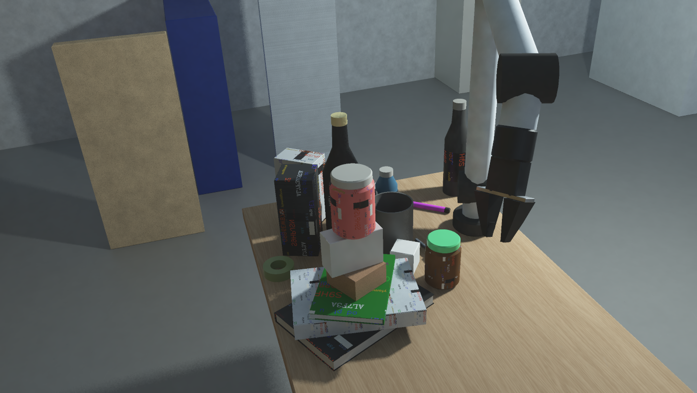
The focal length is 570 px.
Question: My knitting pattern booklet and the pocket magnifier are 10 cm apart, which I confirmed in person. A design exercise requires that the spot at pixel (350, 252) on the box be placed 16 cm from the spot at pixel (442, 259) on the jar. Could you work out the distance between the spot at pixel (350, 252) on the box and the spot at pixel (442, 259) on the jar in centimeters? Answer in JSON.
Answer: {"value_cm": 19}

